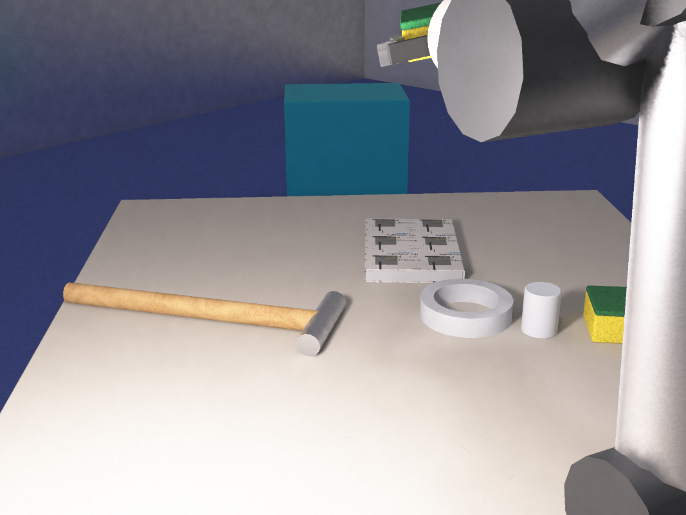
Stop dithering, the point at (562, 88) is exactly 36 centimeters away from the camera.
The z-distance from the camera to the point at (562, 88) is 36 centimeters.
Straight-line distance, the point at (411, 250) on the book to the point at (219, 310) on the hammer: 24 centimeters.
